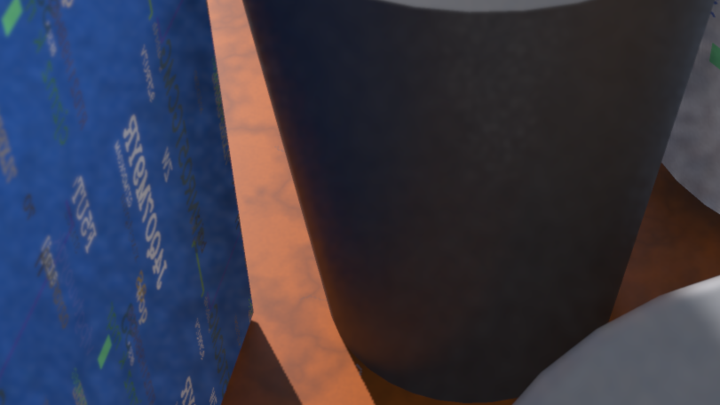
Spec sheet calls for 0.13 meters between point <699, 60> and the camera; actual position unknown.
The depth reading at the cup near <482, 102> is 0.17 meters.
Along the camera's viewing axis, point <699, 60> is 0.23 meters out.
